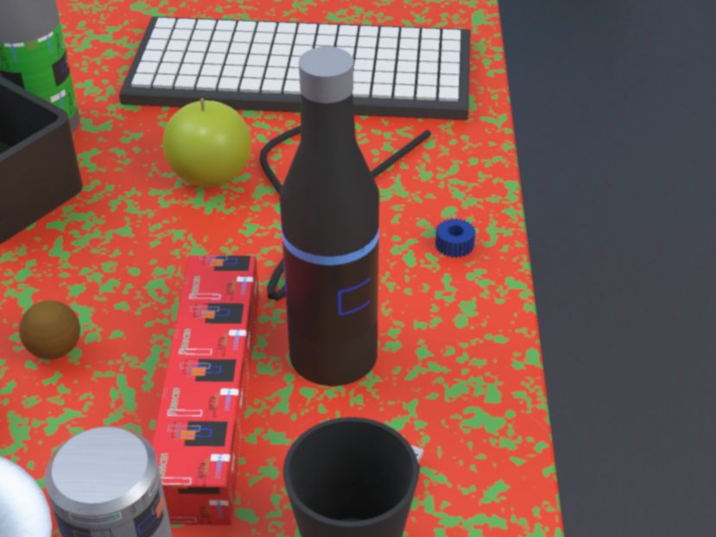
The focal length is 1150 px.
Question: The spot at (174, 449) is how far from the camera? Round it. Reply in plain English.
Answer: Relative to the camera, the spot at (174, 449) sits at a depth of 67 cm.

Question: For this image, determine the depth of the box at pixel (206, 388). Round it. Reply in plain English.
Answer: Seen from the camera, the box at pixel (206, 388) lies at a depth of 71 cm.

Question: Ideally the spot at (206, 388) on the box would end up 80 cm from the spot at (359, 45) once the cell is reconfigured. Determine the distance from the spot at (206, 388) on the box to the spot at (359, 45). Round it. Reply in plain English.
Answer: Measured point to point, the spot at (206, 388) on the box and the spot at (359, 45) are 44 cm apart.

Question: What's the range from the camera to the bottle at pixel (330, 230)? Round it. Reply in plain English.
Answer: The distance from the camera to the bottle at pixel (330, 230) is 67 cm.

